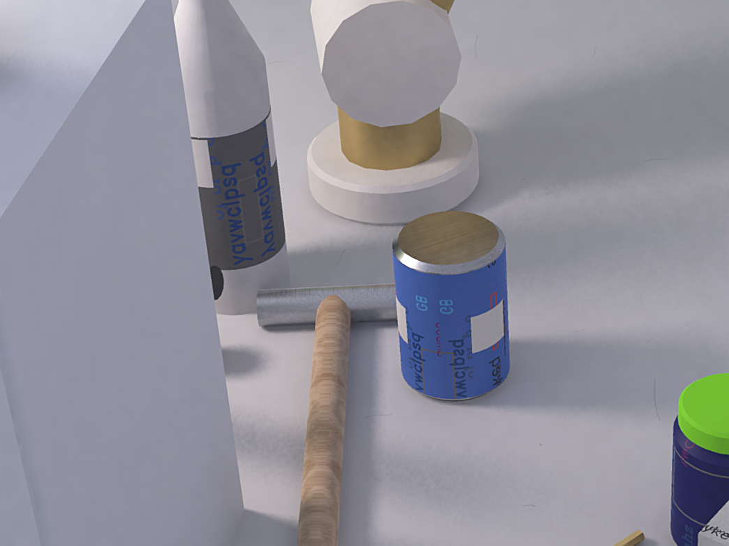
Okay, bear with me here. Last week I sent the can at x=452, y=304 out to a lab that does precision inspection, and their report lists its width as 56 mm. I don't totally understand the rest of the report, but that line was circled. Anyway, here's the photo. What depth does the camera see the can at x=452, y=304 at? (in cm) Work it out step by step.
True span = 5.6 cm (from the question)
Edges: (396, 307), (506, 304)
Span in pixels = √((506 - 396)² + (307 - 304)²) = 110 px
Focal length ≈ 1780 px
Distance = focal length × true span / span in pixels = 1780 × 5.6 / 110 = 90.6 cm
